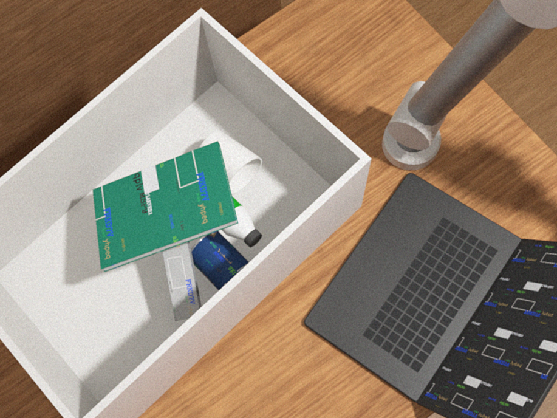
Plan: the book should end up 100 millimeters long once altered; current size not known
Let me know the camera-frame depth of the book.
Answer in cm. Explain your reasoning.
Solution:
Real span ≈ 24.3 cm
Opposite edges: (97, 229), (228, 181)
Span in the image = sqrt((228 - 97)^2 + (229 - 181)^2) = 140 px
Focal length ≈ 680 px
Distance = focal length * real span / span in the image = 680 * 24.3 / 140 = 118.0 cm
